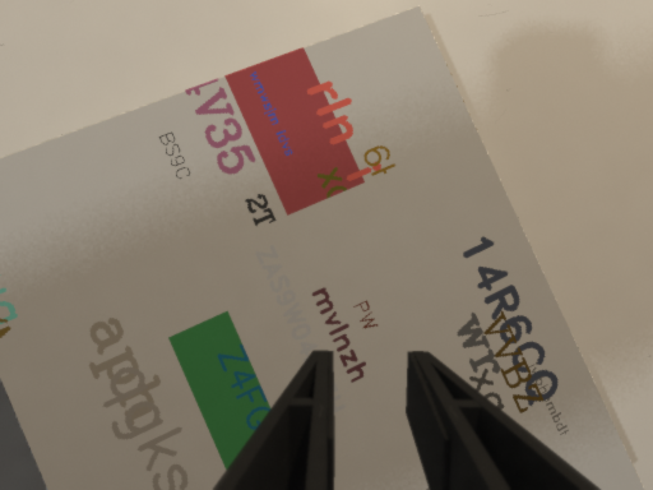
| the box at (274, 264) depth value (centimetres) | 16 |
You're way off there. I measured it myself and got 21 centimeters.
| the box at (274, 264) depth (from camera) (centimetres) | 21 |
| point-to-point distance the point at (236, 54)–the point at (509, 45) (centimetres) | 16 |
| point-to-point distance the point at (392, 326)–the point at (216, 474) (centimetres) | 10 |
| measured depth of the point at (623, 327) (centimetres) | 26 |
